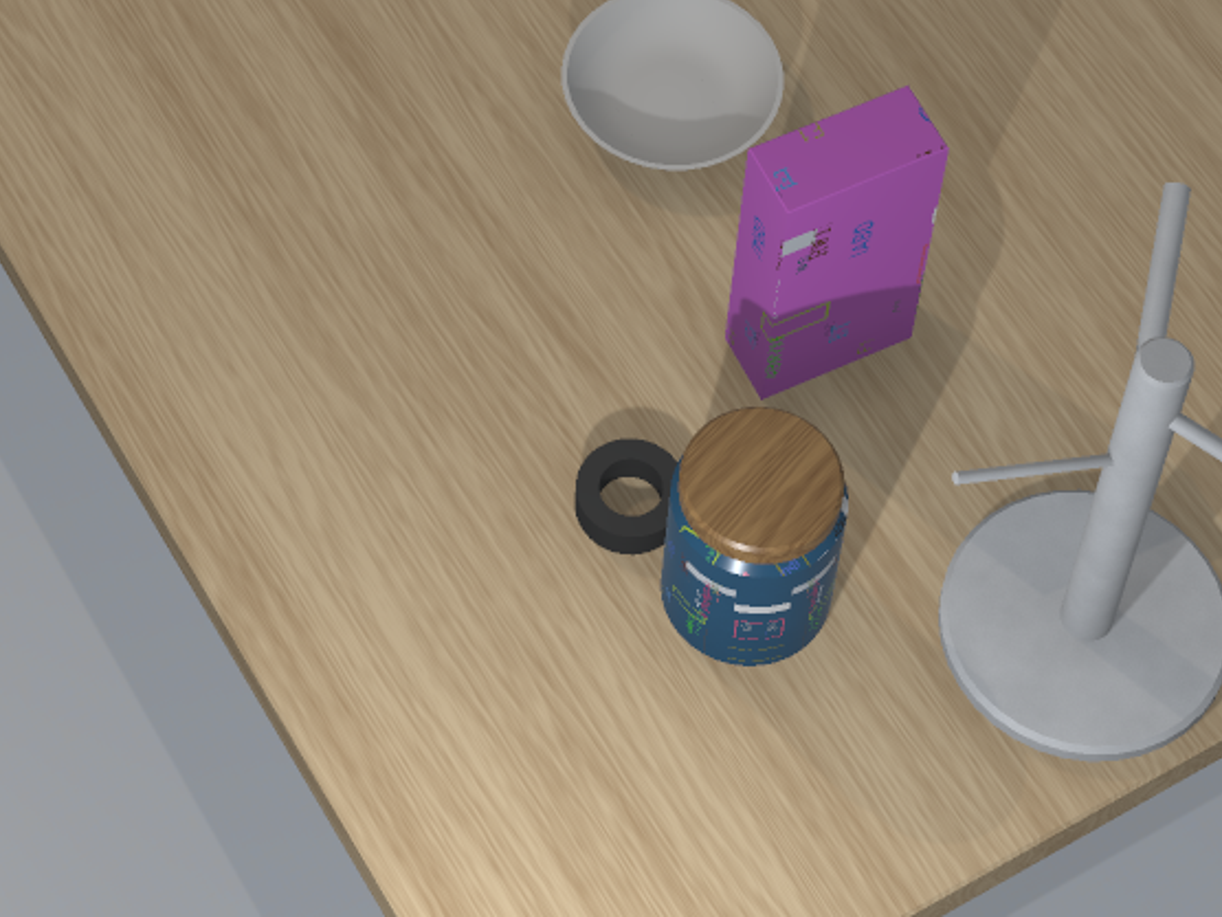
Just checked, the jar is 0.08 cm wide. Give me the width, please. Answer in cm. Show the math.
0.08 cm can't be right, so I'll go by the picture.
Depth ~ 184.9 cm
Opposite edges: (666, 526), (841, 546)
Apparent size = sqrt((841 - 666)**2 + (546 - 526)**2) = 176 px
Focal length ~ 3940 px
Actual size = depth * apparent size / focal length = 184.9 * 176 / 3940 = 8.3 cm
